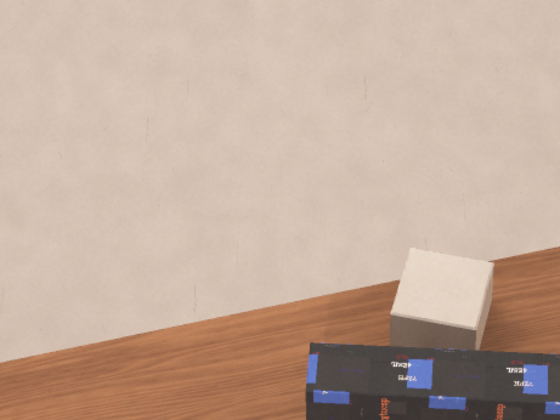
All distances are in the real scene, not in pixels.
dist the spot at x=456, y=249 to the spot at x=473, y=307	0.98 metres
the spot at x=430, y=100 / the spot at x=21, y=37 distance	0.48 metres
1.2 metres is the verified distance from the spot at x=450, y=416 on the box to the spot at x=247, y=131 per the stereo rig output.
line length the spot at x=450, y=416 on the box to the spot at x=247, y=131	1.2 metres
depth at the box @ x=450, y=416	1.3 metres
